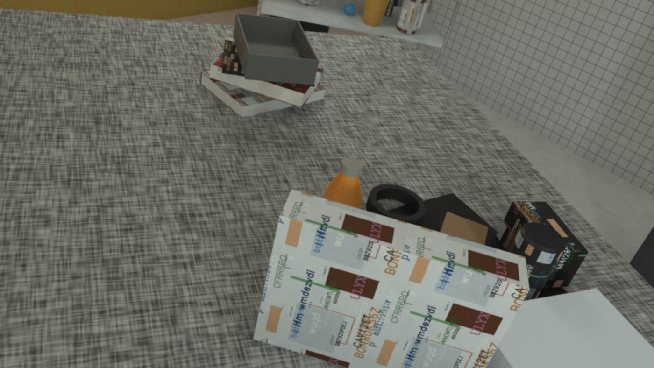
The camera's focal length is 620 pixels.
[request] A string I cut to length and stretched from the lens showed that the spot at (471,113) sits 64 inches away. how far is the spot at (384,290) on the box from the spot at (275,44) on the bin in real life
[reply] 35 inches
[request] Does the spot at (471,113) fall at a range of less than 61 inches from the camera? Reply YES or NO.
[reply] NO
